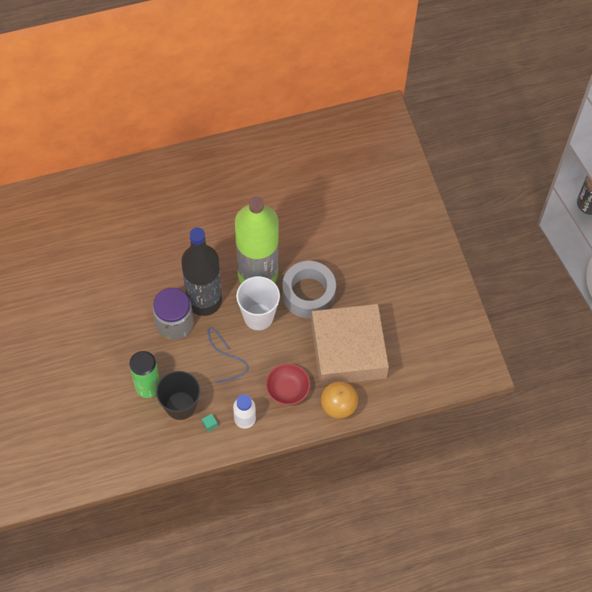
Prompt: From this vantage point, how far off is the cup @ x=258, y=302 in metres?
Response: 2.92 meters

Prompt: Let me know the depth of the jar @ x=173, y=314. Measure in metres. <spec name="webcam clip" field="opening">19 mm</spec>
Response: 2.81 meters

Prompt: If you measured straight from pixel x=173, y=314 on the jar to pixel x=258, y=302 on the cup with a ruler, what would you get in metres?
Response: 0.21 meters

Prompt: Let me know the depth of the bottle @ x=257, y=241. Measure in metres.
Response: 2.73 meters

